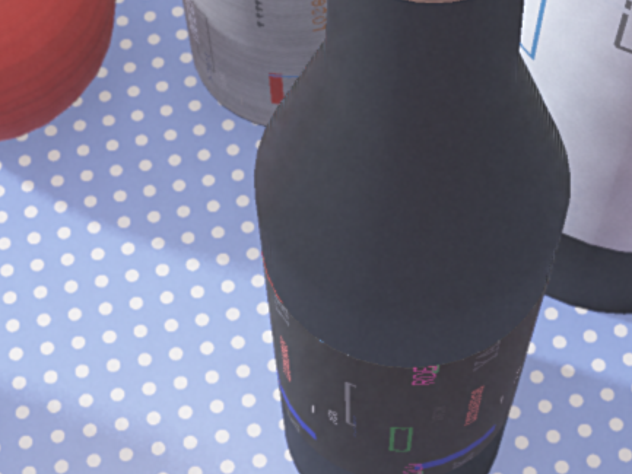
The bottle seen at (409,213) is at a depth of 244 mm.
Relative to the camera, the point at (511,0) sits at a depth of 211 mm.
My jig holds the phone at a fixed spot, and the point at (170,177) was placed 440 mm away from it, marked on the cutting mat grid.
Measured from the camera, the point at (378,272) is 258 mm away.
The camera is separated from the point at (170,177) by 440 mm.
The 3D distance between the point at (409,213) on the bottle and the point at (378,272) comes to 16 mm.
